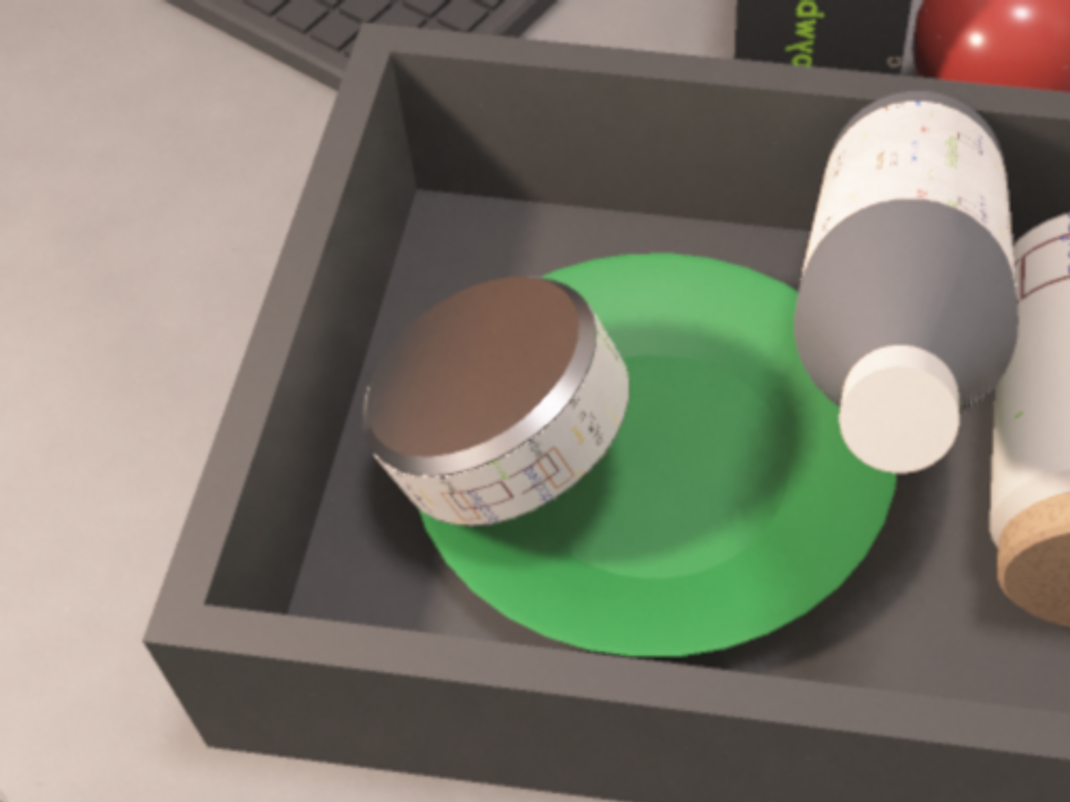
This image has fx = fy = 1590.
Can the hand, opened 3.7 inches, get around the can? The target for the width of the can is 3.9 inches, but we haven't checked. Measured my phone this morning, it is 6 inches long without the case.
yes
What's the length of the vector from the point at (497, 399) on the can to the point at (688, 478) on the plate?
Approximately 3.6 inches.
